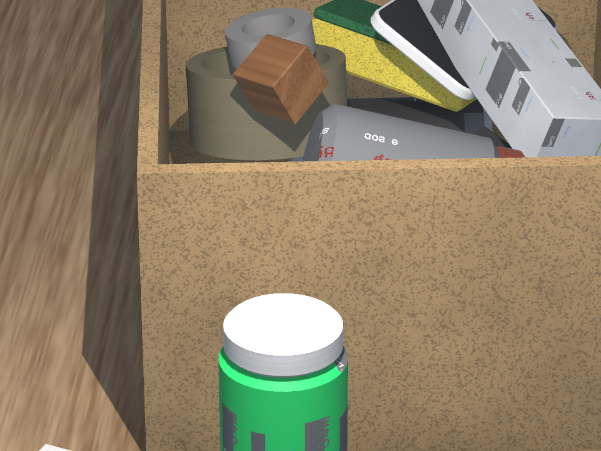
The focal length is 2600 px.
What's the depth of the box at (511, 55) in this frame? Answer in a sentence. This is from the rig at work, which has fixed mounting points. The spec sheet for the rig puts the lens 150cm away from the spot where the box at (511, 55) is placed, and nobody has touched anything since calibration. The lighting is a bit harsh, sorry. Relative to the camera, the box at (511, 55) sits at a depth of 150cm.
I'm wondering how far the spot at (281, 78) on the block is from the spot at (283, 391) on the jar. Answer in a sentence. Measured point to point, the spot at (283, 391) on the jar and the spot at (281, 78) on the block are 29cm apart.
